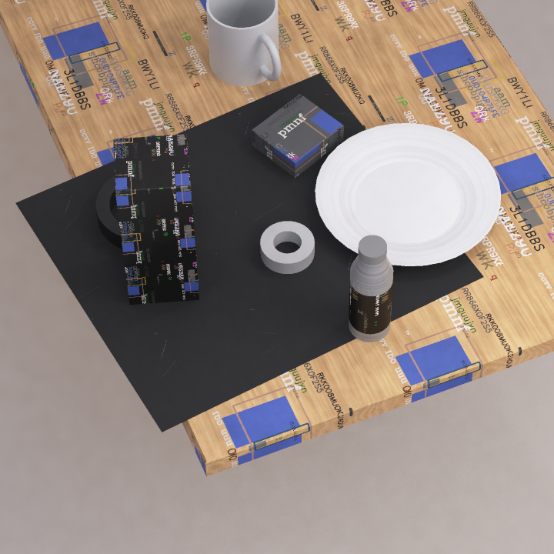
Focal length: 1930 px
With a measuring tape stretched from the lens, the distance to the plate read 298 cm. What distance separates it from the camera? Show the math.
Distance from the camera = 298.0 cm (as stated)
So the depth is 298.0 cm.
